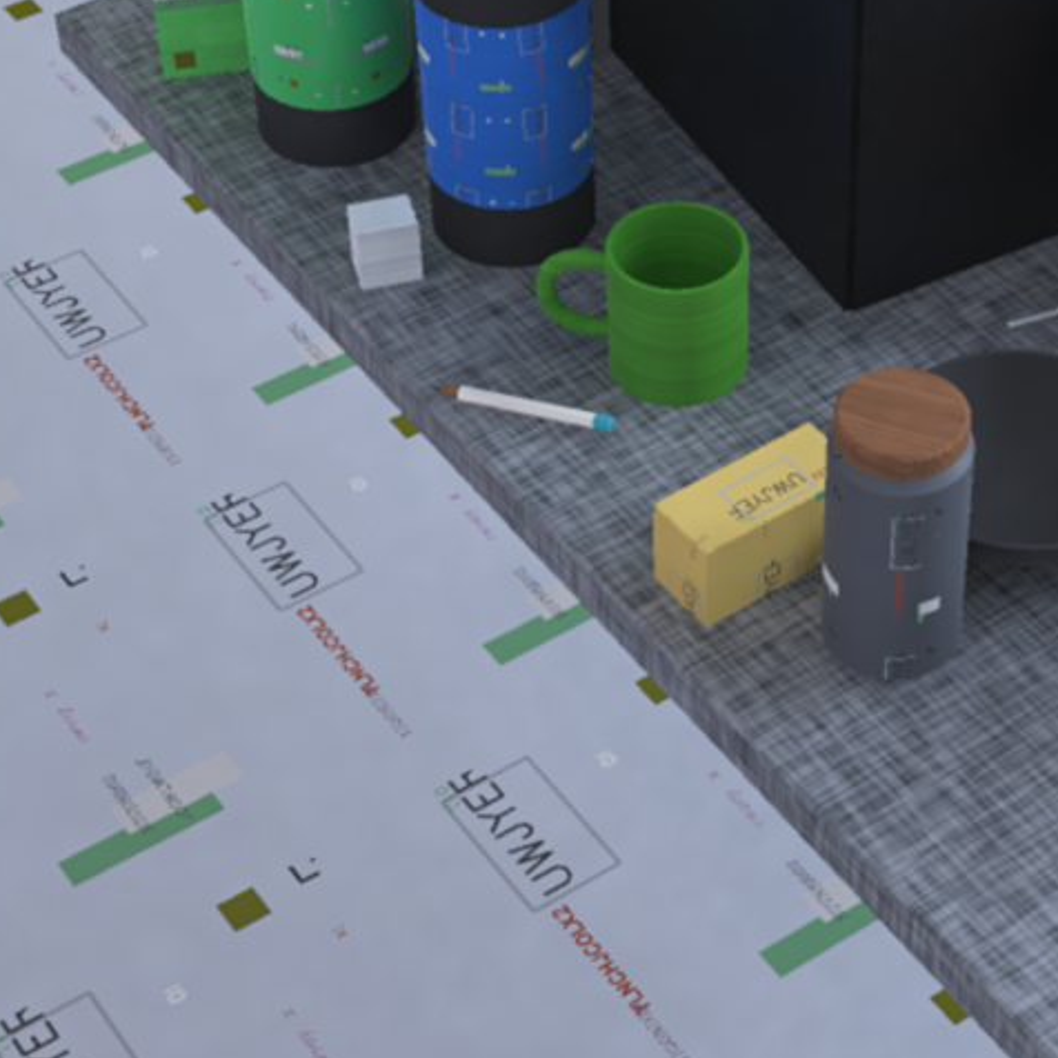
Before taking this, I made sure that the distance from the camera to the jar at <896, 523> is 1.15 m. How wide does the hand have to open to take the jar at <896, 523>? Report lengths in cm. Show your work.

Distance ≈ 115.0 cm (your figure)
Opposite edges: (826, 521), (968, 525)
Span in pixels = √((968 − 826)² + (525 − 521)²) = 142 px
Focal length ≈ 3100 px
Actual span = distance × span in pixels / focal length = 115.0 × 142 / 3100 = 5.3 cm
